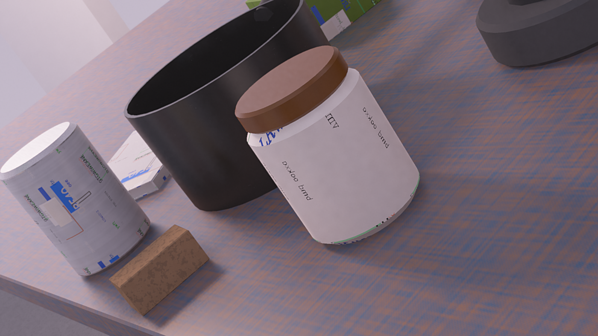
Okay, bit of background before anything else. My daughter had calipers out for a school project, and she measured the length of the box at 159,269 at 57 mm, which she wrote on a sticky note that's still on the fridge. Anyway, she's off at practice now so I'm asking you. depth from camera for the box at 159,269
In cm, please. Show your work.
Real size = 5.7 cm (as stated)
Opposite edges: (124, 298), (195, 239)
Size in pixels = sqrt((195 - 124)^2 + (298 - 239)^2) = 92 px
Focal length: about 890 px
Distance from the camera = focal length * real size / size in pixels = 890 * 5.7 / 92 = 55.1 cm
